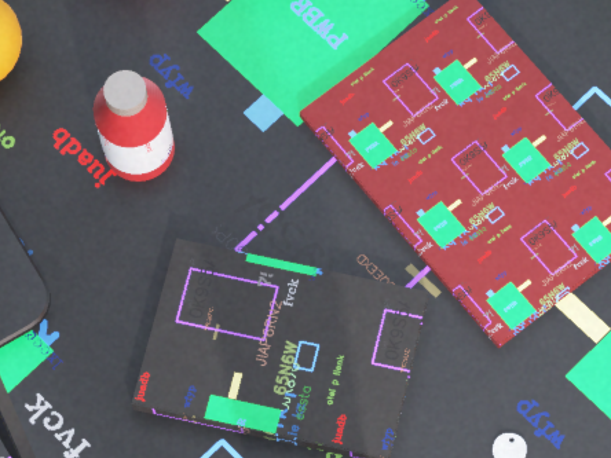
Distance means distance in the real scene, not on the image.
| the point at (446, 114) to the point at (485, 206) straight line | 0.08 m |
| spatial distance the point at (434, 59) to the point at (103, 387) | 0.34 m |
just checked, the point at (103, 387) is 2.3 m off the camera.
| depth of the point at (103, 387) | 2.3 m |
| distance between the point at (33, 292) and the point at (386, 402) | 0.26 m |
